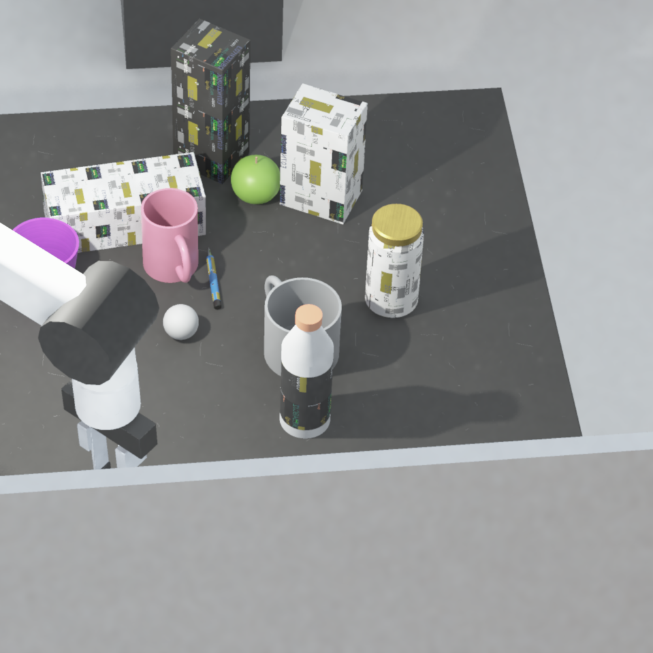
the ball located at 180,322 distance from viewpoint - 2.85 m
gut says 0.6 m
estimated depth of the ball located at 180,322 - 2.85 m
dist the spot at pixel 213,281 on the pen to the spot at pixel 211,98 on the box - 0.23 m
